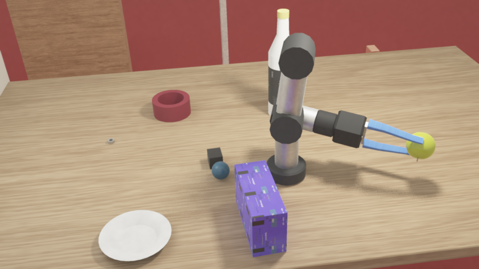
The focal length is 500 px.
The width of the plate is 0.145 metres.
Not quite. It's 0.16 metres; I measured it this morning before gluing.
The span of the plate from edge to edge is 0.16 metres.
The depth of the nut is 1.458 metres.
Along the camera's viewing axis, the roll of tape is 1.535 metres out.
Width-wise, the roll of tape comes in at 0.115 metres.
